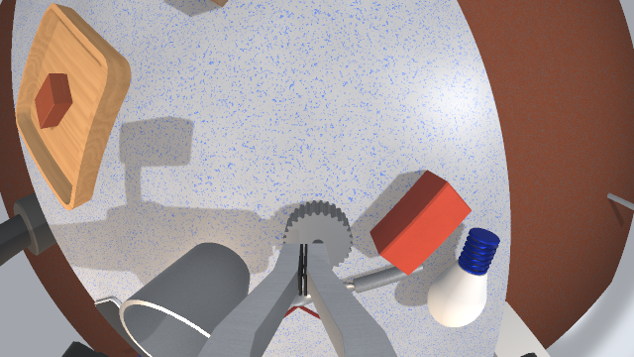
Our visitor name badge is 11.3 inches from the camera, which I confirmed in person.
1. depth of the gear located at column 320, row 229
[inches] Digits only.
5.4
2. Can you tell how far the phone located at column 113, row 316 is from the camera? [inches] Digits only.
7.4
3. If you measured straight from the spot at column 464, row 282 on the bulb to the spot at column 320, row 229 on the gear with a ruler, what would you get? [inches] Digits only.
4.2
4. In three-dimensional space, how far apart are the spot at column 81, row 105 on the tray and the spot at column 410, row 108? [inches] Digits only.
10.4
